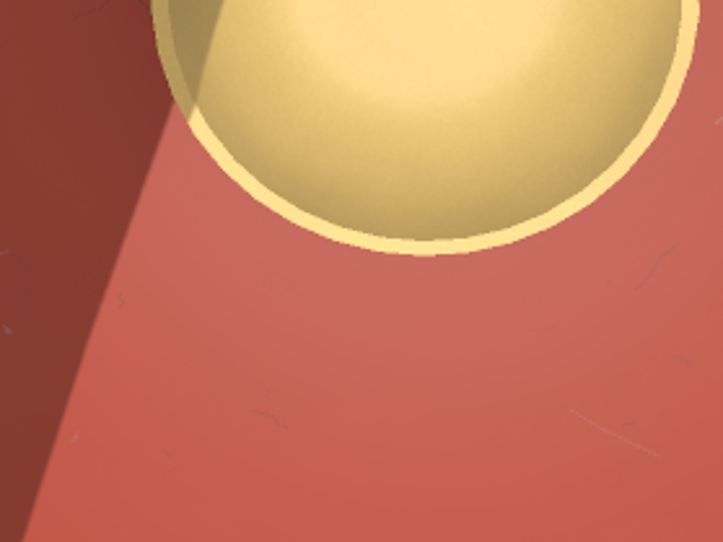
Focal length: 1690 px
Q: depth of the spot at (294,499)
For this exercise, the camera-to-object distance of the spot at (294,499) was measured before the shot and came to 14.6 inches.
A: 14.6 inches.
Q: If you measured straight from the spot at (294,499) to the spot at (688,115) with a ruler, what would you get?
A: Roughly 4.8 inches.
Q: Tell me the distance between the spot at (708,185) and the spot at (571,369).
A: Roughly 2 inches.
